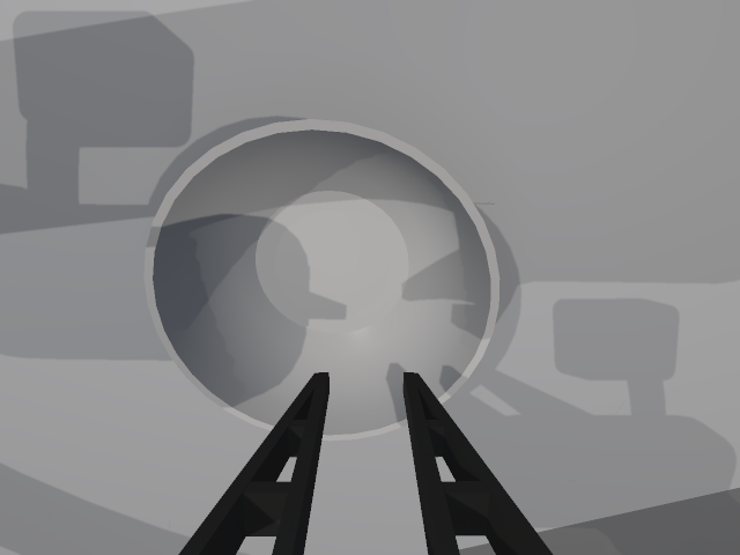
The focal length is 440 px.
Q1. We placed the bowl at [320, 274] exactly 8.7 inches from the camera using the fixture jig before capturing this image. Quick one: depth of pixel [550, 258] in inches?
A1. 8.7

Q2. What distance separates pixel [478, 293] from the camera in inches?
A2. 7.3

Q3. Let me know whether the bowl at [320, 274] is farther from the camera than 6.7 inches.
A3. yes

